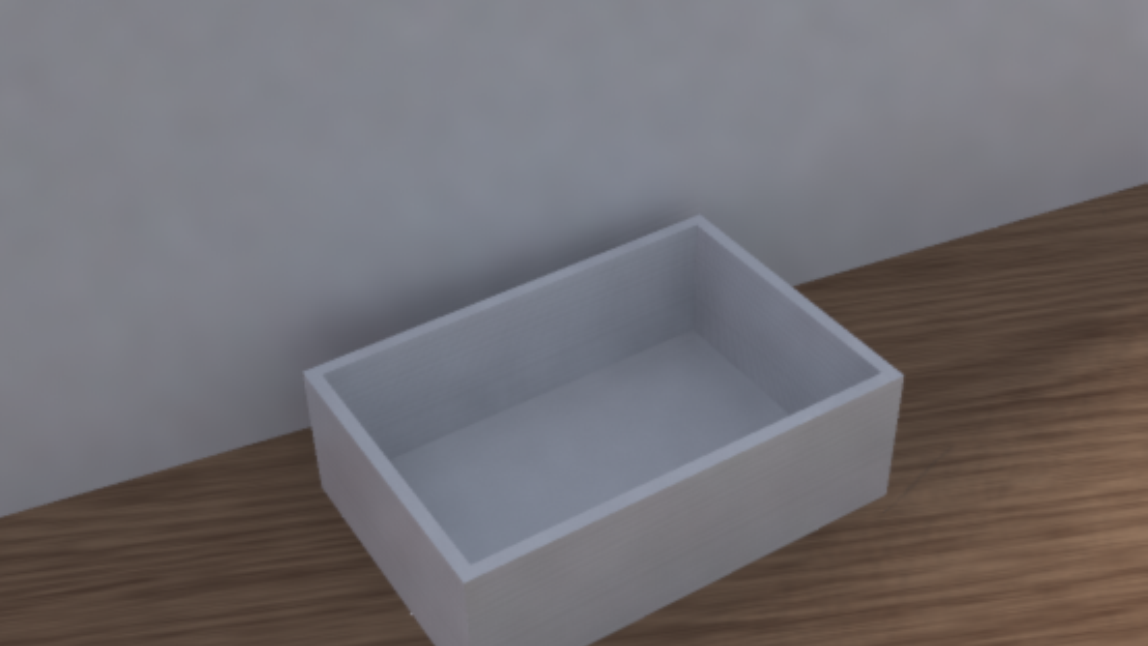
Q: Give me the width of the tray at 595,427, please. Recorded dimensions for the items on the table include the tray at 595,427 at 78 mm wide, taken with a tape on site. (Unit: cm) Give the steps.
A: True size ≈ 7.8 cm (your figure)
So the width is 7.8 cm.
